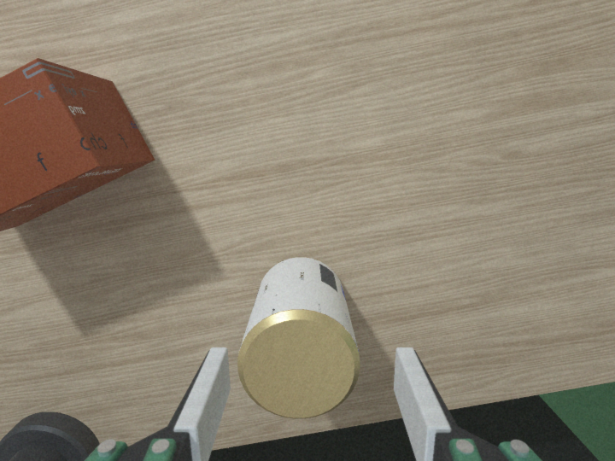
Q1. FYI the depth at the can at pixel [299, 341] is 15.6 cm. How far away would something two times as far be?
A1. 31.2 cm

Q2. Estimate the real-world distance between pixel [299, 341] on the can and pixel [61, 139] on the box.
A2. 13.1 cm

